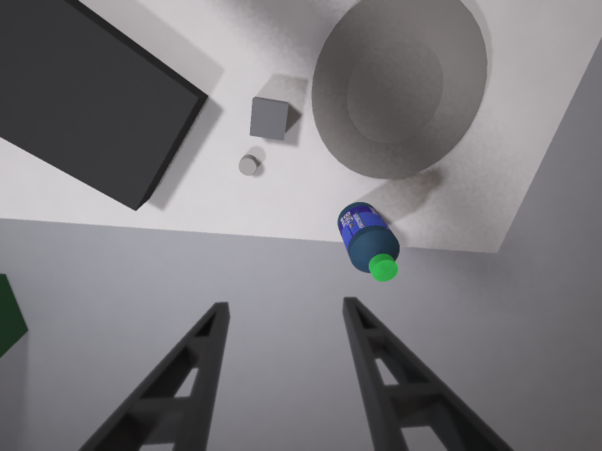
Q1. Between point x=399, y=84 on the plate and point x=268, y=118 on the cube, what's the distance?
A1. About 16.7 cm apart.

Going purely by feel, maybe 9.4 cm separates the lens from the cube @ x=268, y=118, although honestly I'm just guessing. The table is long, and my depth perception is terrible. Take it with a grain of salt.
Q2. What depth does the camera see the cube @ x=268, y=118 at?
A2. Around 33.2 cm.

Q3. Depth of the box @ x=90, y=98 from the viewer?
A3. About 30.8 cm from the camera.

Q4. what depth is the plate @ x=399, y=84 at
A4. The depth is 35.7 cm.

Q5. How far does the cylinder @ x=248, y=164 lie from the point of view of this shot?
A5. The depth is 37.4 cm.

